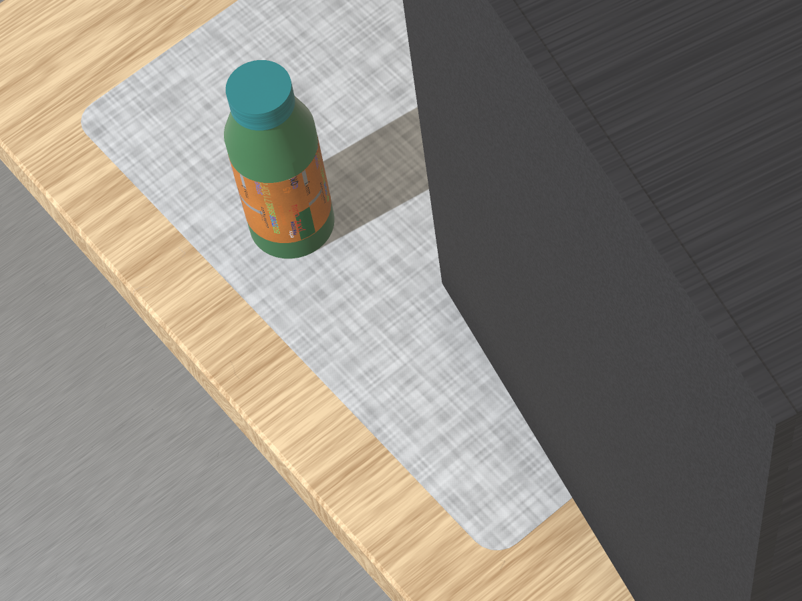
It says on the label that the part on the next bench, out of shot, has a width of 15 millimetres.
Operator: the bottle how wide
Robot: Approximately 42 millimetres.
